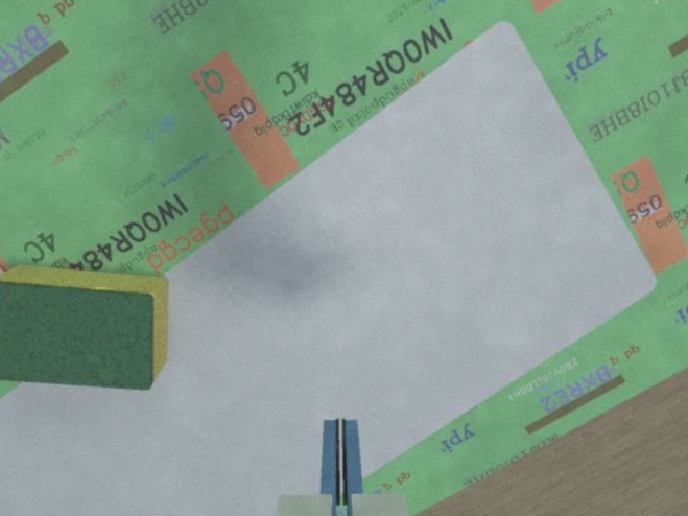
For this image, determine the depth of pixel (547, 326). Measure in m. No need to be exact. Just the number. 0.32
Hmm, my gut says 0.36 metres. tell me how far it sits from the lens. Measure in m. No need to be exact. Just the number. 0.32
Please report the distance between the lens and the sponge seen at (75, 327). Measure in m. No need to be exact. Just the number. 0.27
